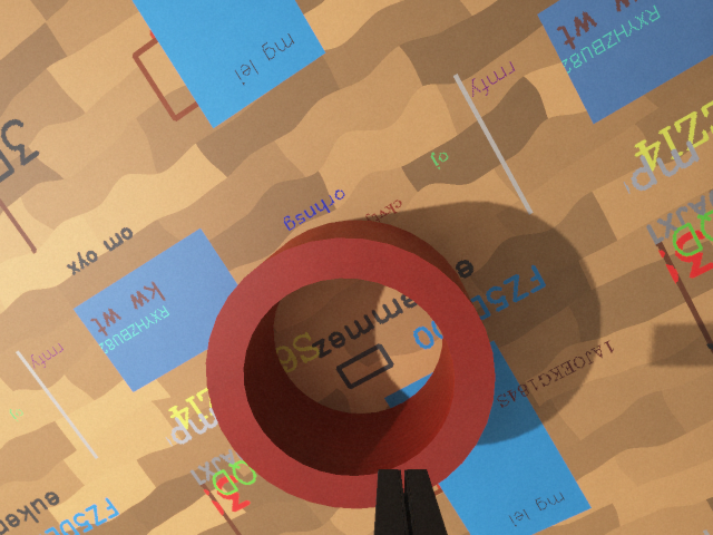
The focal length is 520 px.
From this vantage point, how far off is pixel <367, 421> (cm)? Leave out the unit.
23.4
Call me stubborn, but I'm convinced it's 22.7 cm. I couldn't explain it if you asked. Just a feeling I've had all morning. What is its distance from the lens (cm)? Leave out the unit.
23.4
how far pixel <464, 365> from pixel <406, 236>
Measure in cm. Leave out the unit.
5.5
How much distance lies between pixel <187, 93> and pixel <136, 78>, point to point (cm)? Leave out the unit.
2.2
